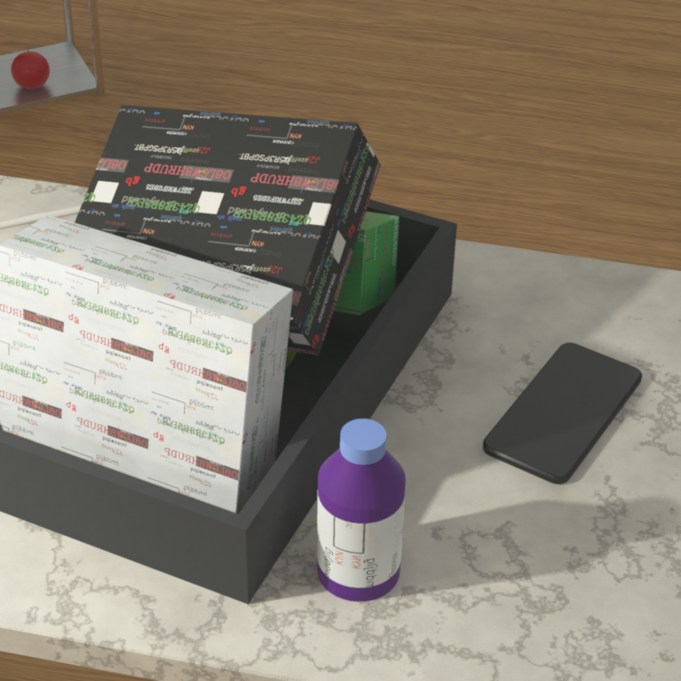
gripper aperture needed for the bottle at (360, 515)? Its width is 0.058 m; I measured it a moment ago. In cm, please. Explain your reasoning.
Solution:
True size ≈ 5.8 cm, as given
No estimate is needed, so the answer is 5.8 cm.
